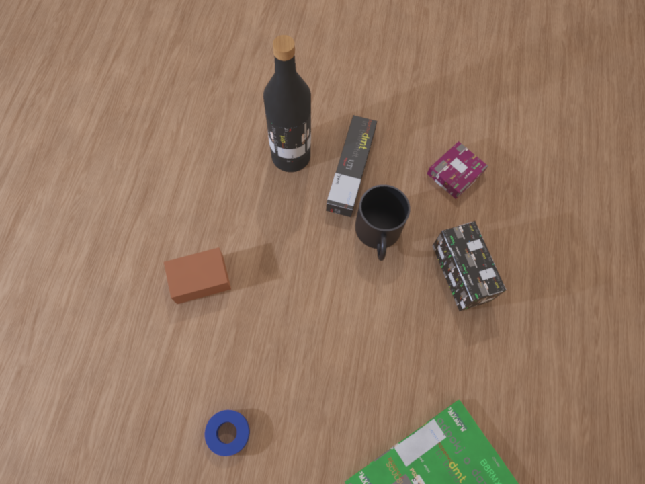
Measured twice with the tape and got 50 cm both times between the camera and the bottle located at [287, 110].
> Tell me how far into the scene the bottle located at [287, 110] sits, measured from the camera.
50 cm
